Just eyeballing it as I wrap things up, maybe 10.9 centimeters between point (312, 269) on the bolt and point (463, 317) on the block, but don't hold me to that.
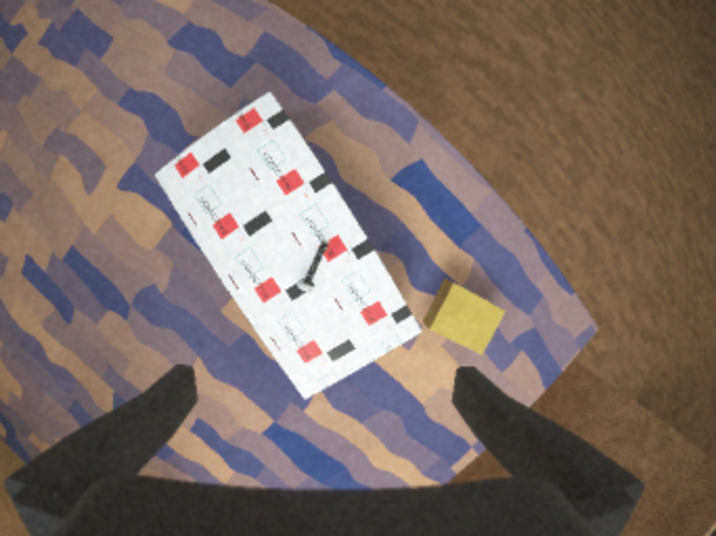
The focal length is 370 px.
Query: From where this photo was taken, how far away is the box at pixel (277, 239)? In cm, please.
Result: 24.9 centimeters
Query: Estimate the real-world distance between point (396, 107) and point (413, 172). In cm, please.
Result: 6.1 centimeters
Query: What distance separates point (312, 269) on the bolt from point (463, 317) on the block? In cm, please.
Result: 14.5 centimeters
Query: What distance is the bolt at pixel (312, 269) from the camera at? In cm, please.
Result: 24.6 centimeters
